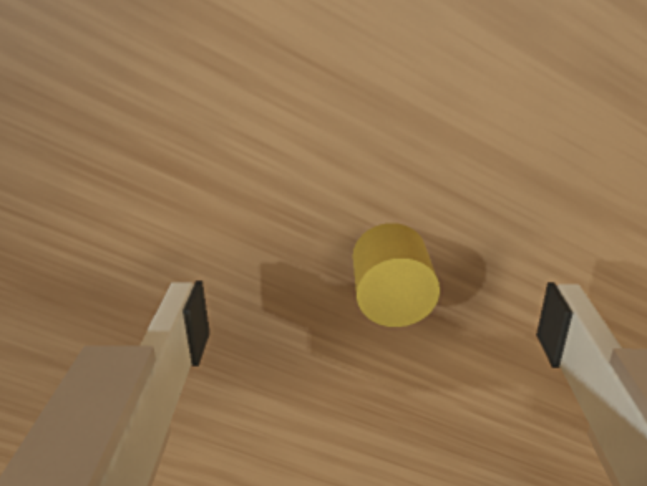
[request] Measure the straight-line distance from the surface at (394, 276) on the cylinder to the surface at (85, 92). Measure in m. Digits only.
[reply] 0.115
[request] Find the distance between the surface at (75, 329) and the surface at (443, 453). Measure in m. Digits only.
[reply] 0.171
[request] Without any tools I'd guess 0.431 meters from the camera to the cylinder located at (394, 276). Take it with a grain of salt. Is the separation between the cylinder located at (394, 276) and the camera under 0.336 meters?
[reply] Yes.
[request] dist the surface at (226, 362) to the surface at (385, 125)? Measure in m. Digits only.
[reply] 0.118
